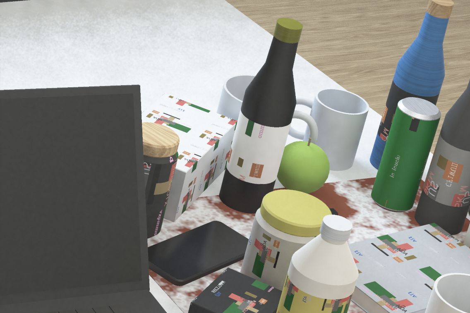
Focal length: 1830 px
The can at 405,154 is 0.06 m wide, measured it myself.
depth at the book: 2.36 m
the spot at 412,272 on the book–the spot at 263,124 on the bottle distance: 0.27 m
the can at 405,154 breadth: 0.06 m
